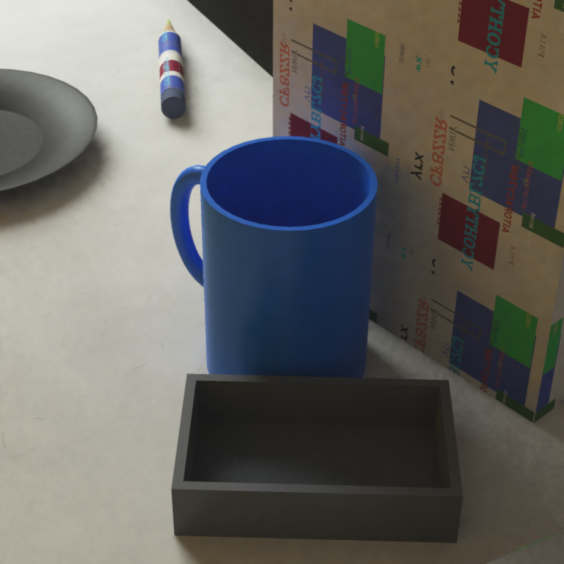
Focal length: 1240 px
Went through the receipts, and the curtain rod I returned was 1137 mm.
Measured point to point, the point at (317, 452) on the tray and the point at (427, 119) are 166 mm apart.
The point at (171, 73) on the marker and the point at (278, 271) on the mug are 348 mm apart.
